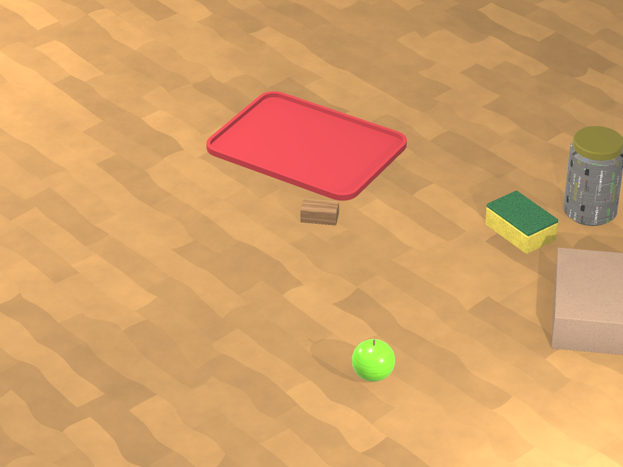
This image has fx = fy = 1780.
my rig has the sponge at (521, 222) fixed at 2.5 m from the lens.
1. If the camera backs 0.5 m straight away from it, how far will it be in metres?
3
